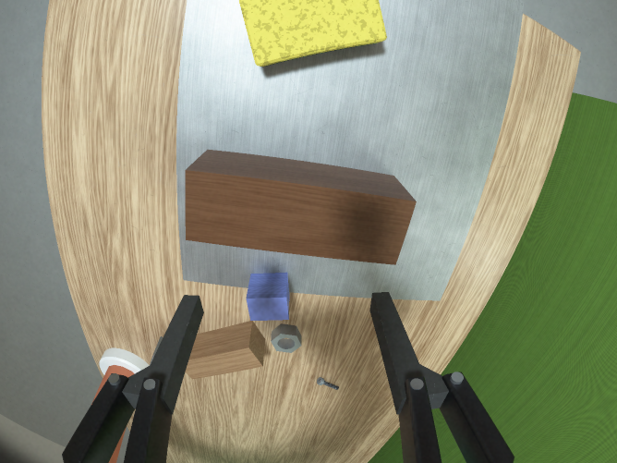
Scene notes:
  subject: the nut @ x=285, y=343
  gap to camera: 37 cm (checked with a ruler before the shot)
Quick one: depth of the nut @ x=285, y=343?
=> The distance between the lens and the nut @ x=285, y=343 is 37 cm.
